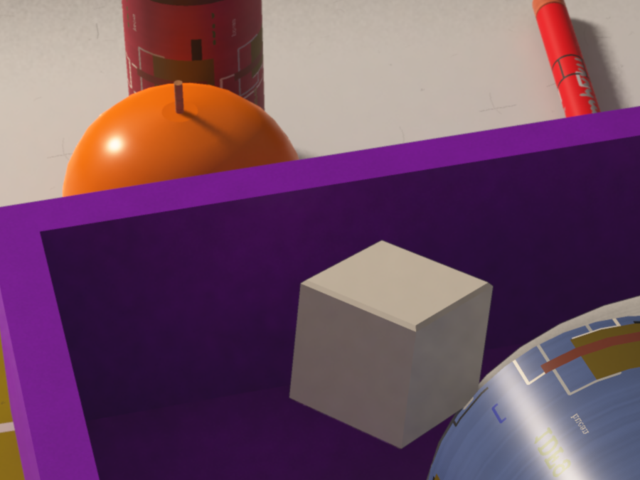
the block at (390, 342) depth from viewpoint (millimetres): 508
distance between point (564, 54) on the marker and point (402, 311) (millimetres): 250
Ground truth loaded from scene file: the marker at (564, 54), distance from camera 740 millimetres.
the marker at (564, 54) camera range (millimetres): 740
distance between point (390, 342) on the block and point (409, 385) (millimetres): 12
